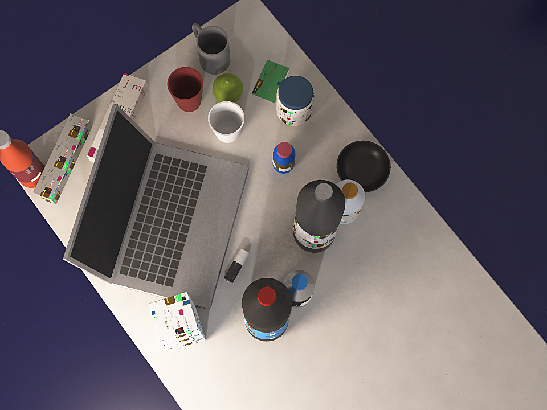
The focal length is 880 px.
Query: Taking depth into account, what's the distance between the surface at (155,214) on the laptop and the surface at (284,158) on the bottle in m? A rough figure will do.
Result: About 0.3 meters.
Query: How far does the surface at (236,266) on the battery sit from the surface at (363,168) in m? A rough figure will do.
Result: About 0.3 meters.
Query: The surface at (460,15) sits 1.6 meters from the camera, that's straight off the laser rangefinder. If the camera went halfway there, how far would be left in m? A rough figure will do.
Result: 0.8 meters.
